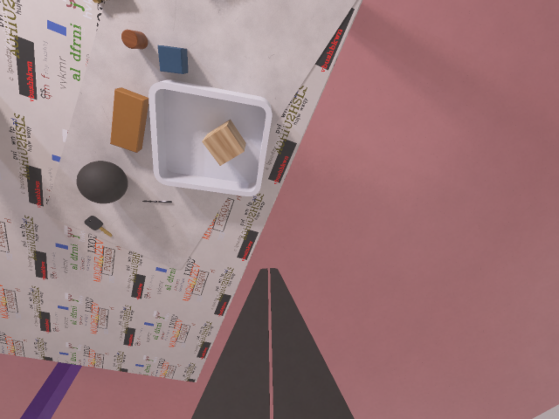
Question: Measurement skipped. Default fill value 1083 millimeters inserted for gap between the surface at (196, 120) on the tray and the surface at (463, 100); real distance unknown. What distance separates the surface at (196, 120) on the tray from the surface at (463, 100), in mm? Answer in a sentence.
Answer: The direct distance between the surface at (196, 120) on the tray and the surface at (463, 100) works out to 1412 millimeters.

